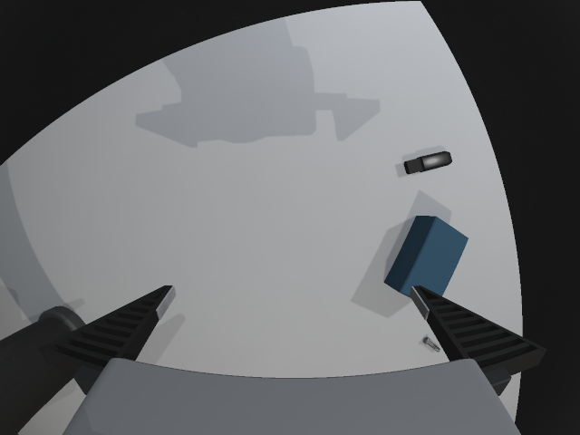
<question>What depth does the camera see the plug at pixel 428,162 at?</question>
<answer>approximately 24.1 cm</answer>
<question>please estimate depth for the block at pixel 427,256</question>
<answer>approximately 21.5 cm</answer>
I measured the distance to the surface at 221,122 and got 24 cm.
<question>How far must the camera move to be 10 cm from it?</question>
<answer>14 cm</answer>
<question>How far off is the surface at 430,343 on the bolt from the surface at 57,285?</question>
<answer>approximately 42.6 cm</answer>
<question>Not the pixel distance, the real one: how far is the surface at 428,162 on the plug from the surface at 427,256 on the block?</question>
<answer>approximately 9.1 cm</answer>
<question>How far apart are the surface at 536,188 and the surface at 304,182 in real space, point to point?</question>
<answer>approximately 131.3 cm</answer>
